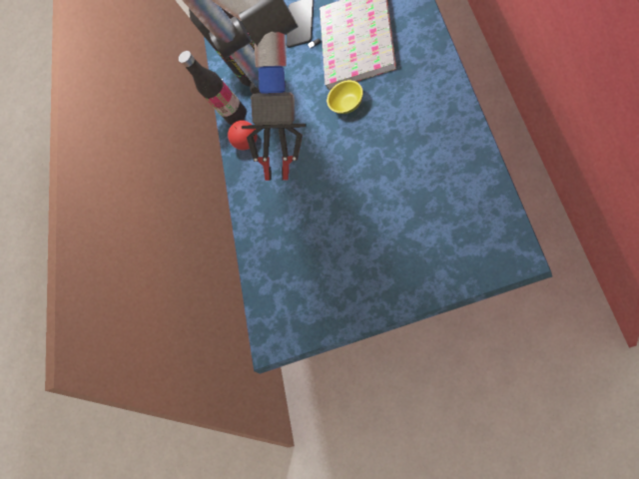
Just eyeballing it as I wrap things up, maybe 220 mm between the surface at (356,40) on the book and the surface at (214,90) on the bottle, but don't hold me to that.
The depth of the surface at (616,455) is 1584 mm.
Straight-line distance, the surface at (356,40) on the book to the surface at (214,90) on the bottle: 358 mm.
